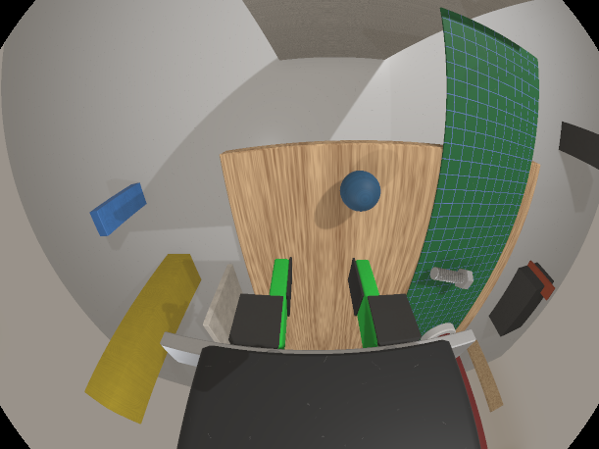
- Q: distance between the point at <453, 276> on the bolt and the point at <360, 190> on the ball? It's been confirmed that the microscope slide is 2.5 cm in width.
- 22.9 cm
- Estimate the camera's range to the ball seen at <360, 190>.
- 19.6 cm
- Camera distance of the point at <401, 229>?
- 26.3 cm
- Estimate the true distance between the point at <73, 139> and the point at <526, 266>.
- 457.5 cm
